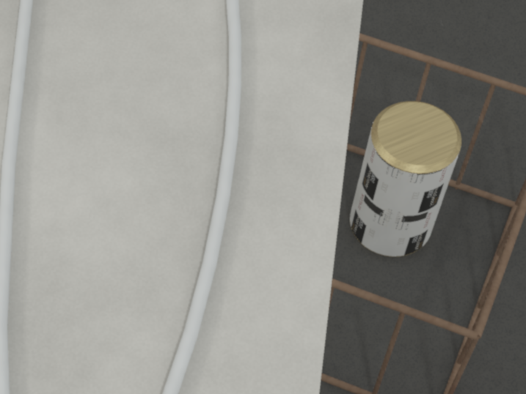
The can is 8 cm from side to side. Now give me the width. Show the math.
Actual span ~ 8.0 cm (your figure)
So the width is 8.0 cm.
